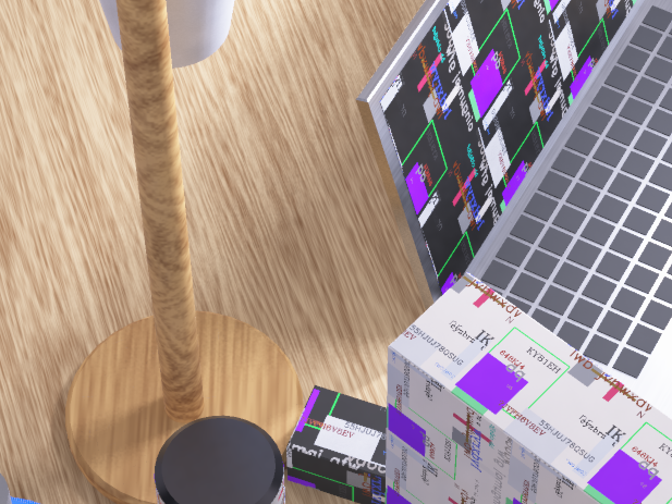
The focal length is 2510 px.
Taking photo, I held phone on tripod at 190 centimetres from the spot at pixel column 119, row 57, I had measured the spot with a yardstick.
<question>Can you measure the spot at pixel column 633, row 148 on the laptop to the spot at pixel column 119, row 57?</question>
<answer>39 centimetres</answer>
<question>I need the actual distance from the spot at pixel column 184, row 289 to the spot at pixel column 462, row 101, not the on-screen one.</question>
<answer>25 centimetres</answer>
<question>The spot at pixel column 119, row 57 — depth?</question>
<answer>190 centimetres</answer>
